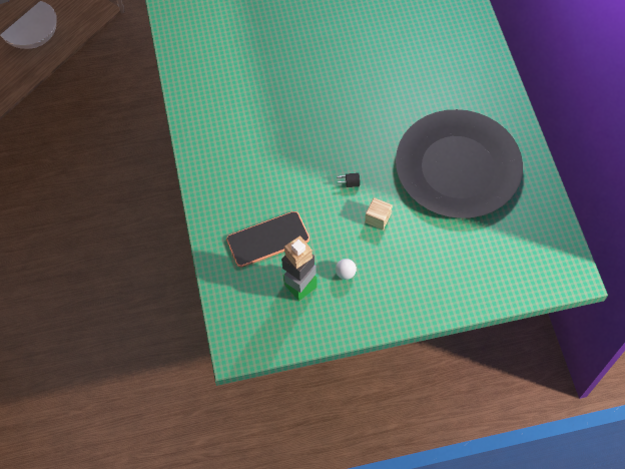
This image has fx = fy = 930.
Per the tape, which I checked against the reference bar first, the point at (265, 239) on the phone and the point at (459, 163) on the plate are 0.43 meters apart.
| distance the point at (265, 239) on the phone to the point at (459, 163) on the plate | 0.43 meters. |
